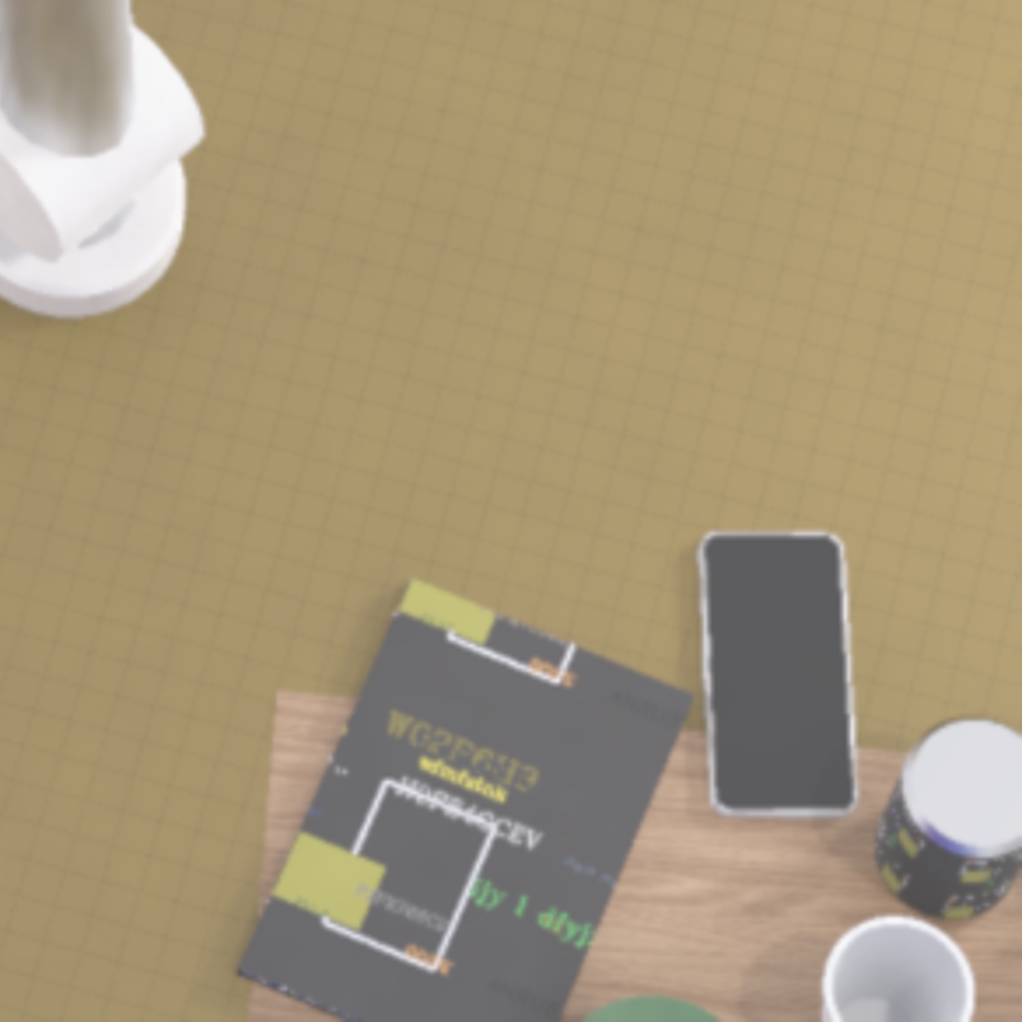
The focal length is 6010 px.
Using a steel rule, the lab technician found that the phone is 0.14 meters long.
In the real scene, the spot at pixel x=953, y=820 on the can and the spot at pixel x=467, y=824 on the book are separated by 0.23 meters, point to point.
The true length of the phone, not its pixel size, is 0.14 meters.
